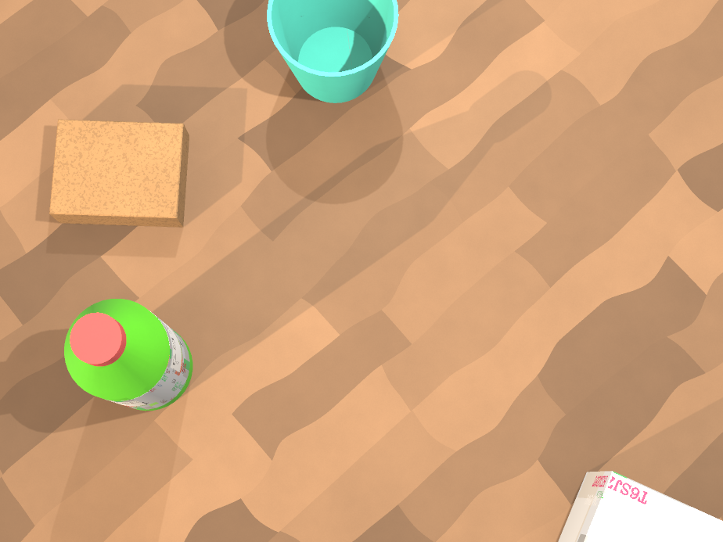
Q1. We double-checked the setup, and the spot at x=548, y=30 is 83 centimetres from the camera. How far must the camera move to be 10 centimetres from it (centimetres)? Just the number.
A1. 73

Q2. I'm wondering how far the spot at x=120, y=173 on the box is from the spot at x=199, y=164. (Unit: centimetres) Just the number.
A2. 6

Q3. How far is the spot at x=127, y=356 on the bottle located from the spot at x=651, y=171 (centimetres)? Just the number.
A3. 41

